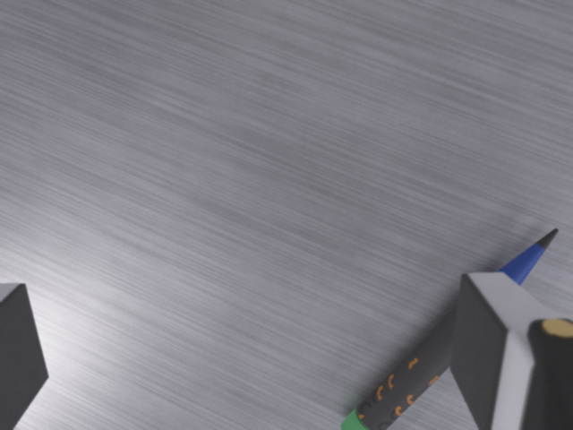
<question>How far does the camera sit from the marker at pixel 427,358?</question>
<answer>~6.4 inches</answer>
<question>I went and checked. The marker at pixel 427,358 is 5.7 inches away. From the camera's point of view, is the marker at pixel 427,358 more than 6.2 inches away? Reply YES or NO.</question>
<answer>NO</answer>
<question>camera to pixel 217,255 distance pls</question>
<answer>~6.5 inches</answer>
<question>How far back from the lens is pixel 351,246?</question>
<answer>~6.1 inches</answer>
